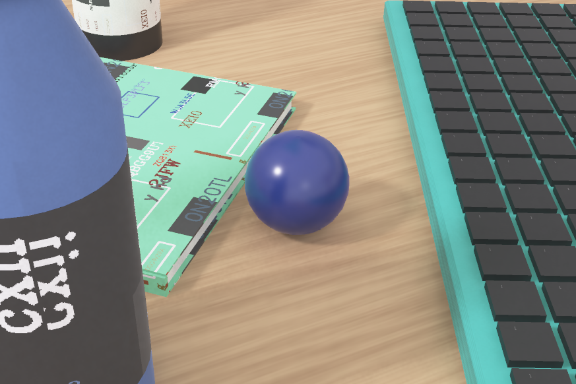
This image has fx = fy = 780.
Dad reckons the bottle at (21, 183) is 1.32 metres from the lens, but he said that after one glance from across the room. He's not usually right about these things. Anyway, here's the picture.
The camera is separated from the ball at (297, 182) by 0.28 metres.
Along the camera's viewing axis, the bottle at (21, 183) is 0.16 metres out.
